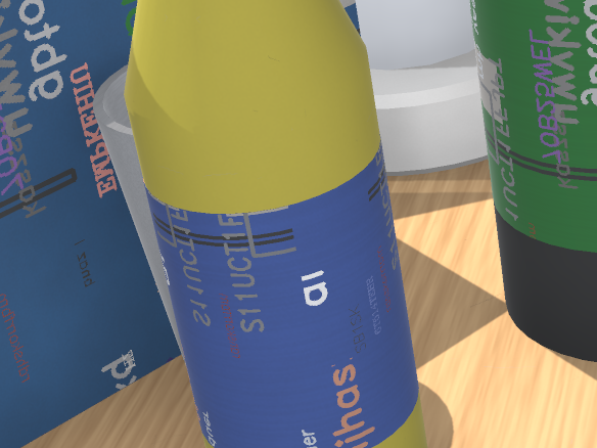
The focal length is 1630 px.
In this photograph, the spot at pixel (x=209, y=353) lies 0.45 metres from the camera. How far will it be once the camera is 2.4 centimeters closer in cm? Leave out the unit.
42.6
